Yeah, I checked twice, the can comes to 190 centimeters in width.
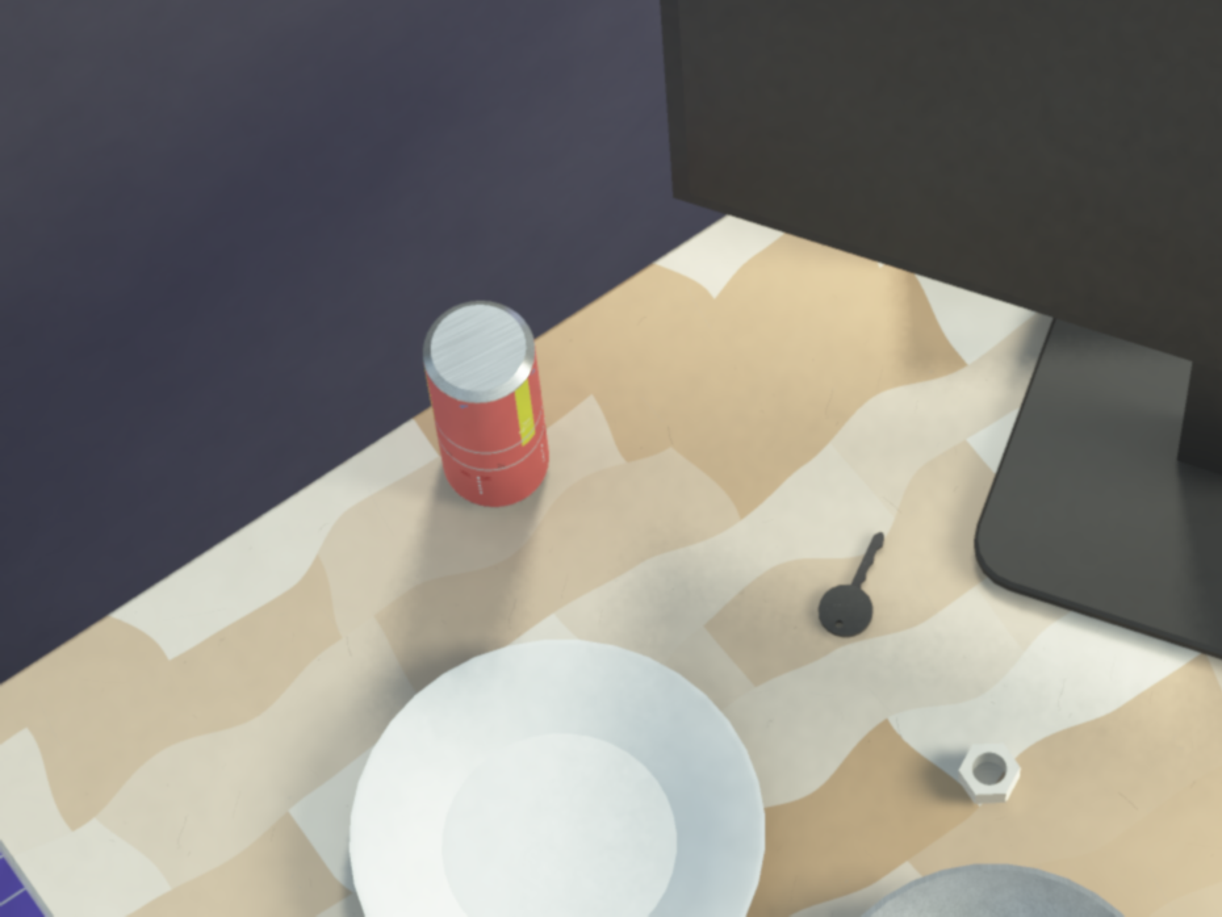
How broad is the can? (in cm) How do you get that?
190 centimeters can't be right, so I'll go by the picture.
Distance ~ 230.7 cm
Edge pixels: (433, 413), (541, 395)
Apparent span = sqrt((541 - 433)**2 + (413 - 395)**2) = 109 px
Focal length ~ 4840 px
Physical span = distance * apparent span / focal length = 230.7 * 109 / 4840 = 5.2 cm
